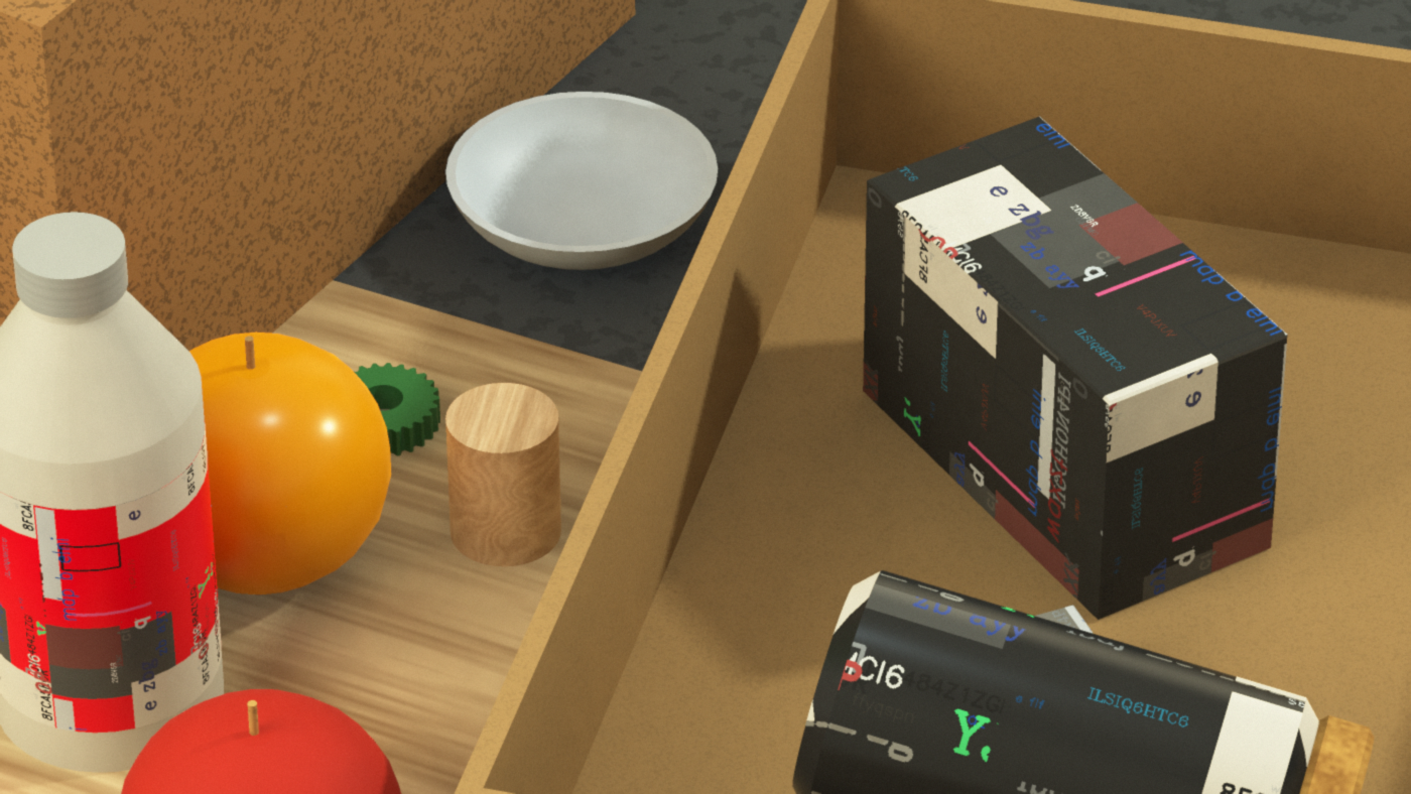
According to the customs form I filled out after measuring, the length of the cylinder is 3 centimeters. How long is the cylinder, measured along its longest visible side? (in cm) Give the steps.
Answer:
Actual span ≈ 3.0 cm (given)
So the length is 3.0 cm.
